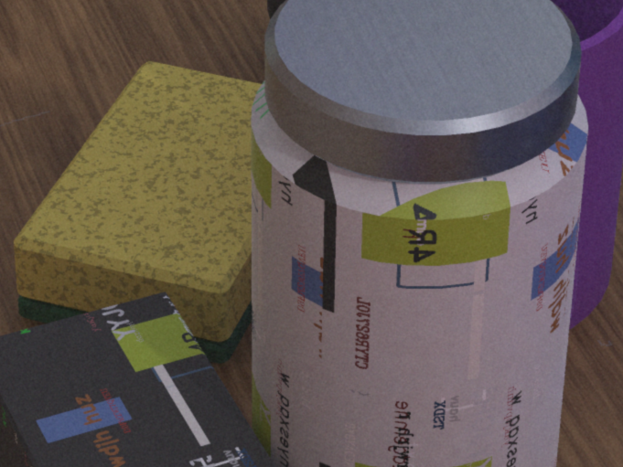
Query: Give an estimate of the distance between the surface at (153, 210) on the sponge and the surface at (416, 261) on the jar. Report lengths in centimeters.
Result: Taking depth into account, the surface at (153, 210) on the sponge and the surface at (416, 261) on the jar are 15.1 cm apart.
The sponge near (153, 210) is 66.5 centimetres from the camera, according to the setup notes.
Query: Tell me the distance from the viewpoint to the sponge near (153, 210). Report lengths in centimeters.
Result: The distance between the lens and the sponge near (153, 210) is 66.5 cm.
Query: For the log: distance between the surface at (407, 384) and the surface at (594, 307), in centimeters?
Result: The Euclidean distance from the surface at (407, 384) to the surface at (594, 307) measures 15.1 cm.
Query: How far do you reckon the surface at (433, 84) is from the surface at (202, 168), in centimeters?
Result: The segment joining the surface at (433, 84) and the surface at (202, 168) has a length of 17.9 cm.
